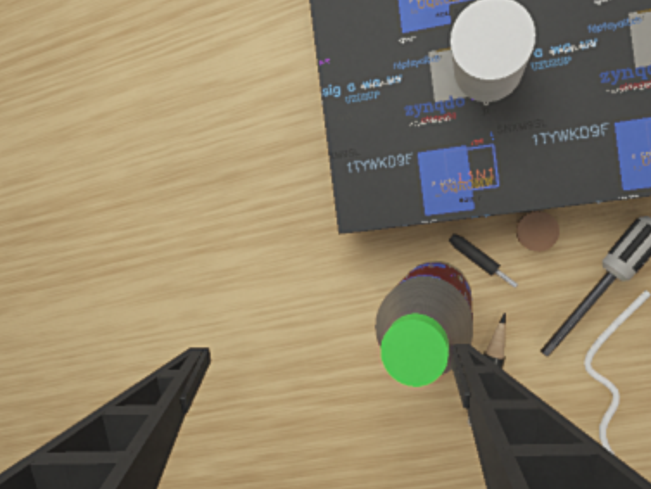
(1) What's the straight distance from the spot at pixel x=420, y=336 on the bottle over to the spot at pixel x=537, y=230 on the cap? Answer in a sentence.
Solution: It comes to 16.2 centimetres.
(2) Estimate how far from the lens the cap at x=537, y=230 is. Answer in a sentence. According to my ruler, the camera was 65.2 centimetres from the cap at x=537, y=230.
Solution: No need to estimate: it's 65.2 centimetres.
